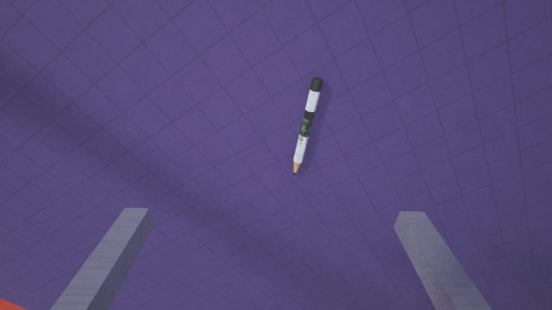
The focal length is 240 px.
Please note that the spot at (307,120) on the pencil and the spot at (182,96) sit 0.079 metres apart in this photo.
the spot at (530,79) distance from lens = 0.145 metres.
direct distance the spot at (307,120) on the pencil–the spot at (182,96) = 0.079 metres.
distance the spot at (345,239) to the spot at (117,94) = 0.211 metres.
